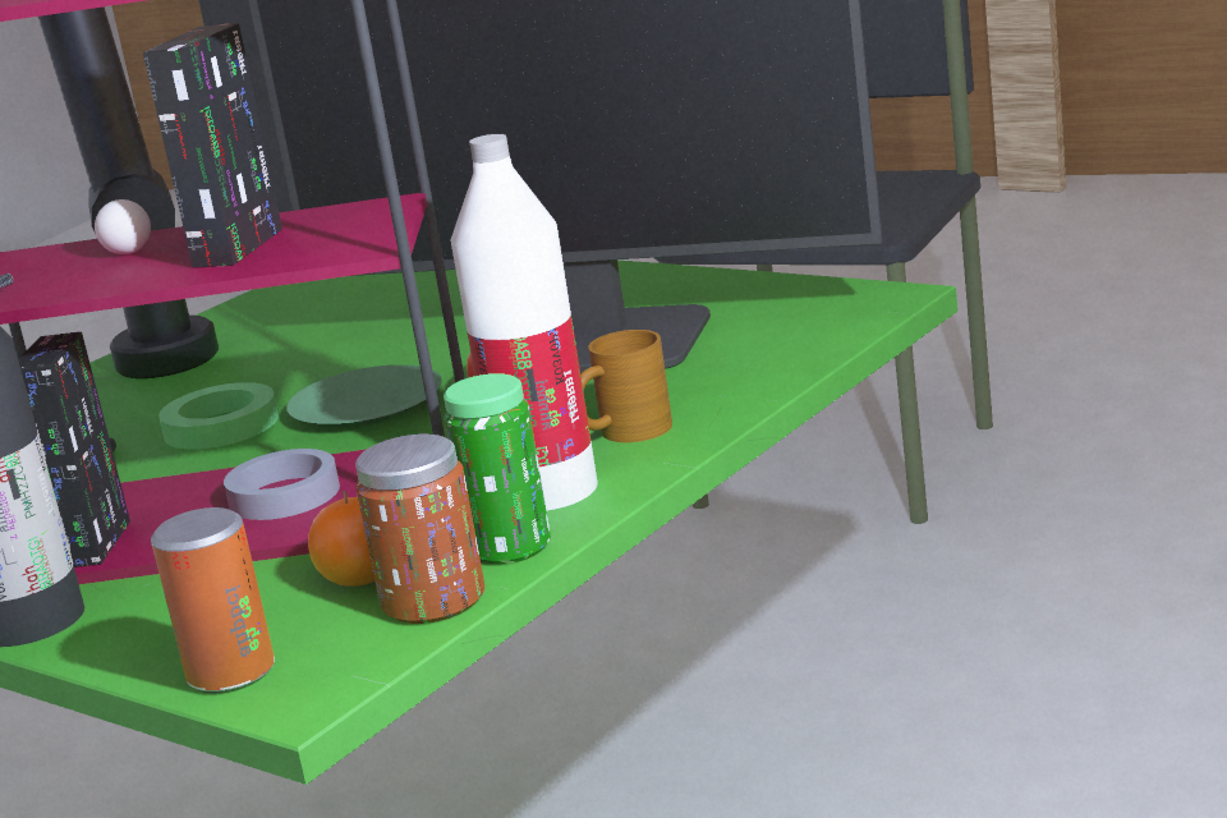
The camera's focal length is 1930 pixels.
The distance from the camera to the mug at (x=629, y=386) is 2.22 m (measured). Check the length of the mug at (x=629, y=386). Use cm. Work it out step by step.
Distance from the camera = 222.0 cm (from the question)
Endpoints: (617, 332), (632, 441)
Apparent span = sqrt((632 - 617)^2 + (441 - 332)^2) = 110 px
Physical span = distance from the camera * apparent span / focal length = 222.0 * 110 / 1930 = 12.7 cm
